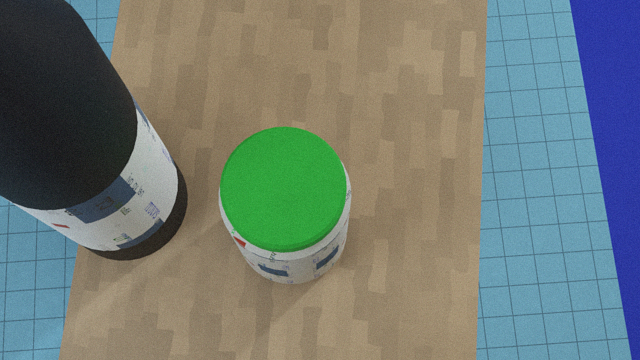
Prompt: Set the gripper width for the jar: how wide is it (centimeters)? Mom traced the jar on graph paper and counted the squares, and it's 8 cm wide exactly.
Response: 8 cm

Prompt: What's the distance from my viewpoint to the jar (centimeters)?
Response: Approximately 46 cm

